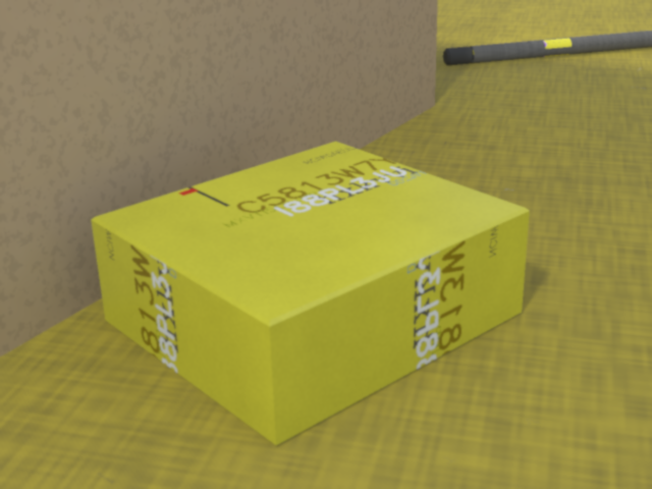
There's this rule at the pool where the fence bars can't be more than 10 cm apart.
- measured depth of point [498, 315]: 23.6 cm
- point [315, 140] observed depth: 33.3 cm
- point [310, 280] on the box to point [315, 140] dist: 14.2 cm
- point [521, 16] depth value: 57 cm
